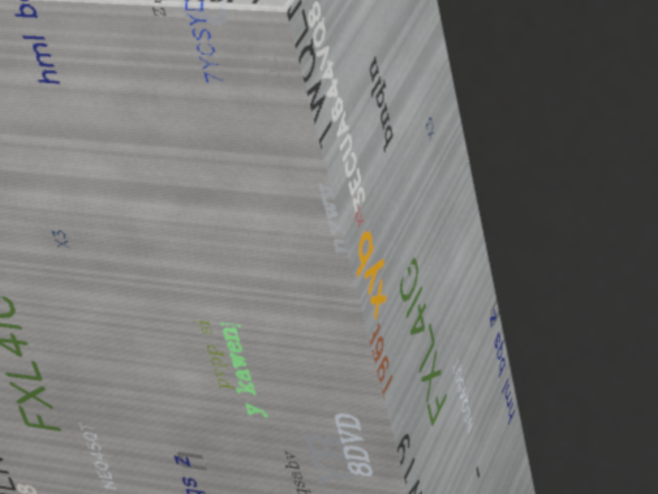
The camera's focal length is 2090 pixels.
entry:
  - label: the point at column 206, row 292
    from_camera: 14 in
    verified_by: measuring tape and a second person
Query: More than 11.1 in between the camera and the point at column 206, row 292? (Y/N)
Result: Y
